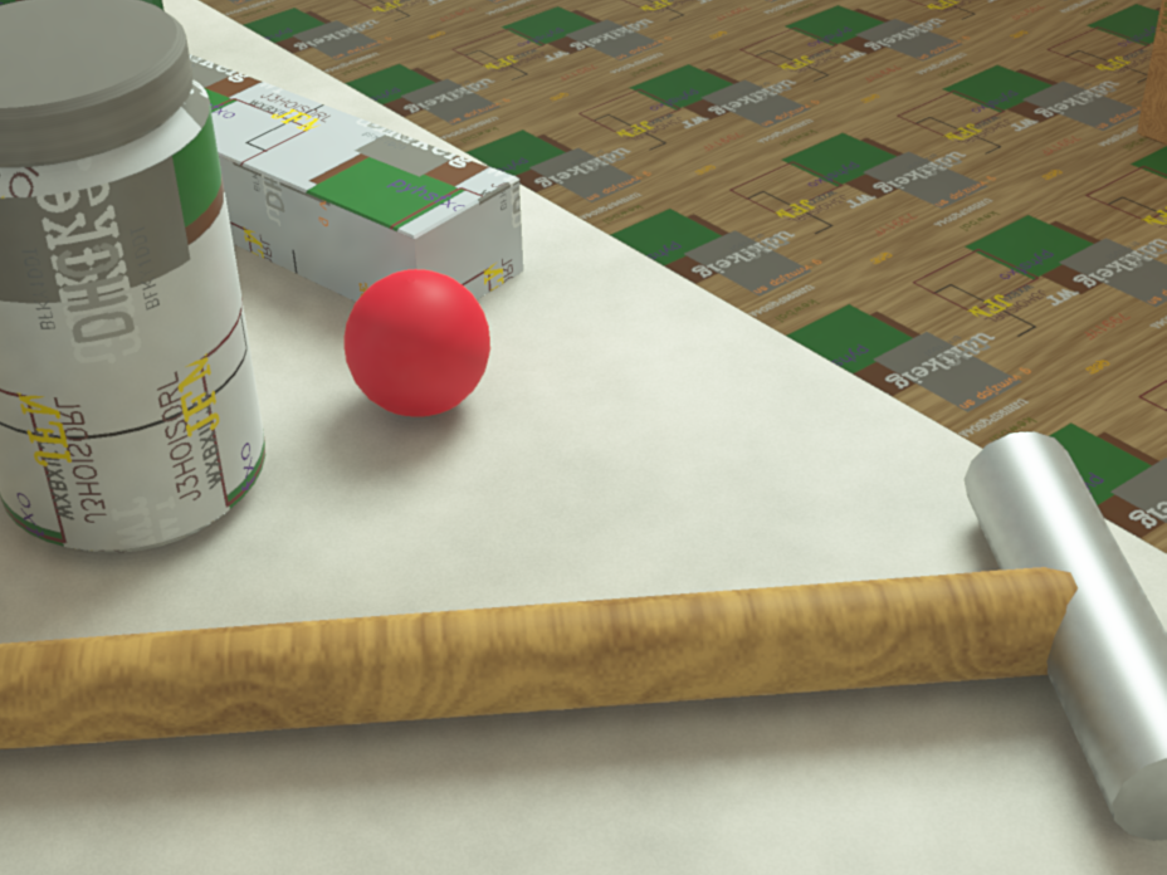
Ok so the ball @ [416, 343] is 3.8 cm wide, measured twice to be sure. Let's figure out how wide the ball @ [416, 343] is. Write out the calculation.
True span = 3.8 cm (your figure)
So the width is 3.8 cm.
